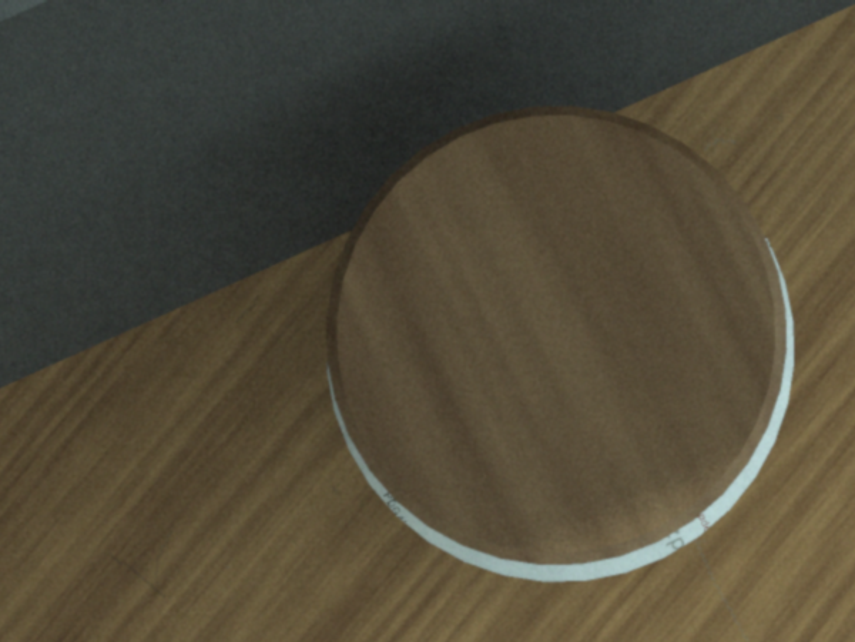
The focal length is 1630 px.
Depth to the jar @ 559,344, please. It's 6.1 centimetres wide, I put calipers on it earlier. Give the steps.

Actual size = 6.1 cm (your figure)
Edge pixels: (327, 343), (793, 343)
Size in pixels = 793 - 327 = 466 px
Depth = focal length × actual size / size in pixels = 1630 × 6.1 / 466 = 21.3 cm
